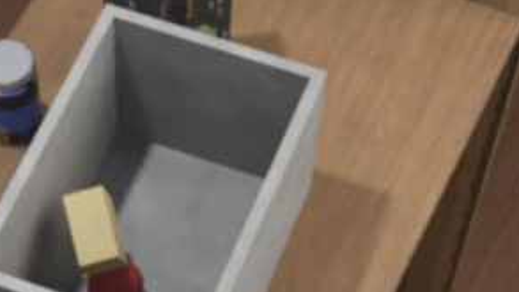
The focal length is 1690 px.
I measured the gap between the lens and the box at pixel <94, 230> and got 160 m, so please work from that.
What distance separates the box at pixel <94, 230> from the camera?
About 1.83 m, going by the photo. Is 160 m a typo?
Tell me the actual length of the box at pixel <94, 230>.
0.09 m.
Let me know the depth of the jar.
1.97 m.
